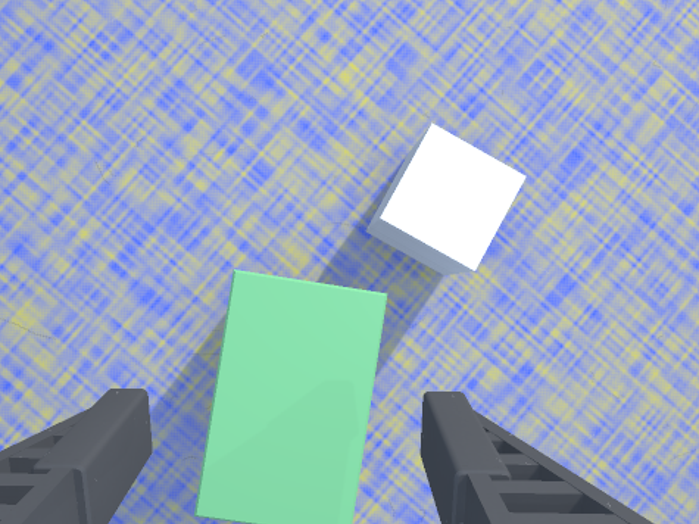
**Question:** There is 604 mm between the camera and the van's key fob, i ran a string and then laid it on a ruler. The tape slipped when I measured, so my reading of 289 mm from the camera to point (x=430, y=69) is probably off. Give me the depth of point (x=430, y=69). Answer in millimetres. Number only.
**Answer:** 244

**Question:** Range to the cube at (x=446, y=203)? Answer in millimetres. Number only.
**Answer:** 199

